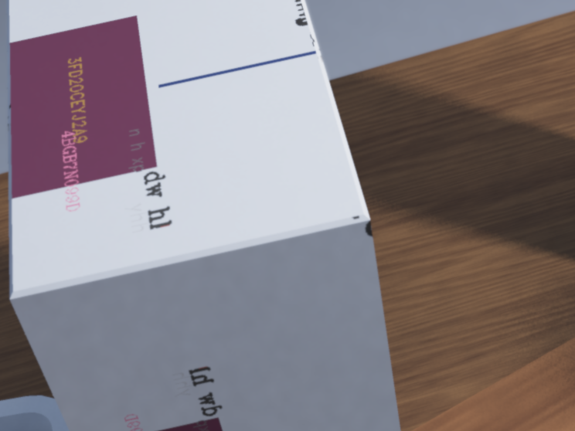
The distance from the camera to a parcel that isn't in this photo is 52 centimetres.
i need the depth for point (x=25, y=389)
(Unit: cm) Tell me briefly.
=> Relative to the camera, point (x=25, y=389) sits at a depth of 46.2 centimetres.
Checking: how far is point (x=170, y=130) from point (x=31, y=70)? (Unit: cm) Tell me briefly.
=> The Euclidean distance from point (x=170, y=130) to point (x=31, y=70) measures 3.7 centimetres.
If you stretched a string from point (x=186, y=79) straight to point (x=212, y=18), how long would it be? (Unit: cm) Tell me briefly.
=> A straight line from point (x=186, y=79) to point (x=212, y=18) would be 1.9 centimetres long.
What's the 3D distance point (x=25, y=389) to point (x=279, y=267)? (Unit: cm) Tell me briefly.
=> In the real scene, point (x=25, y=389) and point (x=279, y=267) are separated by 26.6 centimetres, point to point.
